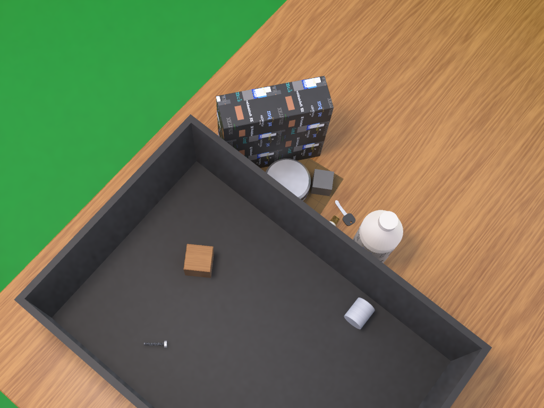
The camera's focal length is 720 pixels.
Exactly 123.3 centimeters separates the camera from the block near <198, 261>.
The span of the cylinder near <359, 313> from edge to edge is 3.5 centimeters.
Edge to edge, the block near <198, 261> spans 4.7 centimeters.
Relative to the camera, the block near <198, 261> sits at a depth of 123.3 centimeters.
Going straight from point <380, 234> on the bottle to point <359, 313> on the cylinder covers 15.8 centimeters.
